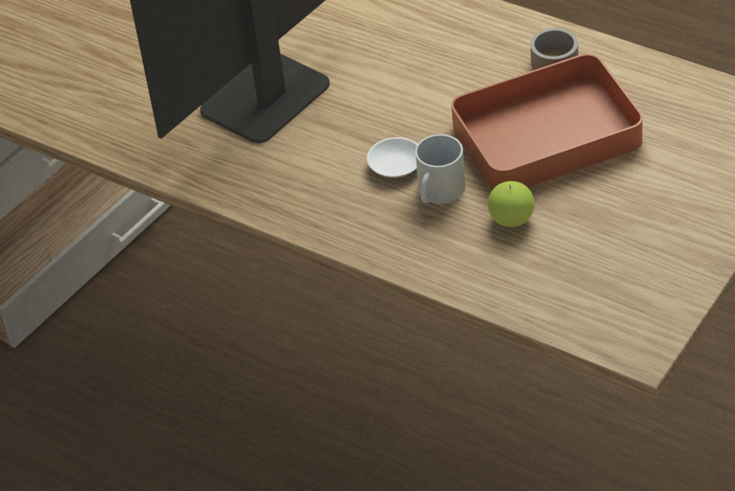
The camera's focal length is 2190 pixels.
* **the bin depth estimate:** 411 cm
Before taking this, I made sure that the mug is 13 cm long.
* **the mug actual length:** 13 cm
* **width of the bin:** 33 cm
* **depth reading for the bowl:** 422 cm
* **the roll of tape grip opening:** 10 cm
